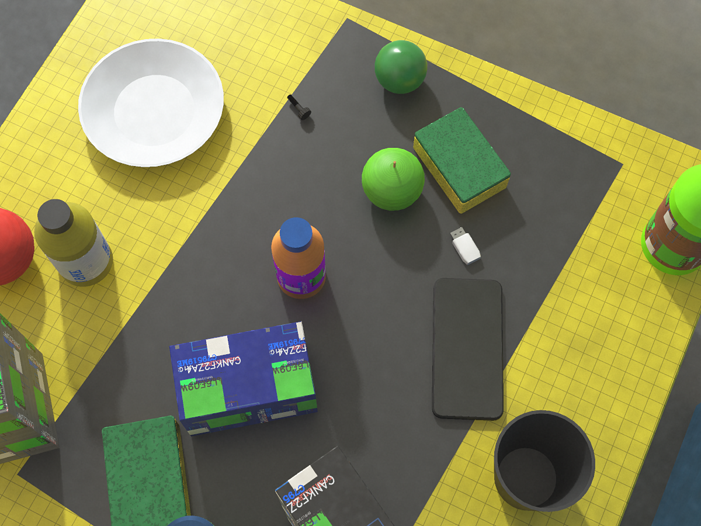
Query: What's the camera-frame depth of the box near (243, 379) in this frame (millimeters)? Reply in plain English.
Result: Along the camera's viewing axis, the box near (243, 379) is 951 millimetres out.
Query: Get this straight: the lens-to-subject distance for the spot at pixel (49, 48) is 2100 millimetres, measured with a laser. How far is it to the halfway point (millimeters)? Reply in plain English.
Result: That would be 1050 millimetres.
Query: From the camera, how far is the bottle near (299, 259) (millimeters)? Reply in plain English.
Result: The bottle near (299, 259) sits 980 millimetres from the camera.
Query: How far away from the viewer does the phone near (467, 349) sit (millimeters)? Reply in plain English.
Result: The camera sees the phone near (467, 349) at a depth of 1041 millimetres.
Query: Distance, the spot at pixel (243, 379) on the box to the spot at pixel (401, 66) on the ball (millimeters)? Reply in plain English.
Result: The straight-line distance between the spot at pixel (243, 379) on the box and the spot at pixel (401, 66) on the ball is 377 millimetres.
